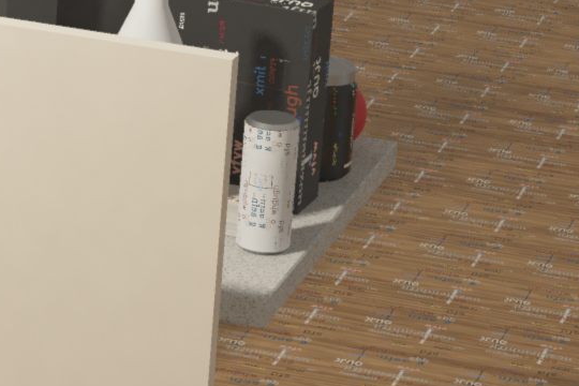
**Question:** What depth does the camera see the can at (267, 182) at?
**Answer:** 3.11 m

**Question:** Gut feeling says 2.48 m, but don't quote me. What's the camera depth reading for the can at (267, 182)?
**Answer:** 3.11 m

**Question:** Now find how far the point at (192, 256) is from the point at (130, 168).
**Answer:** 0.09 m

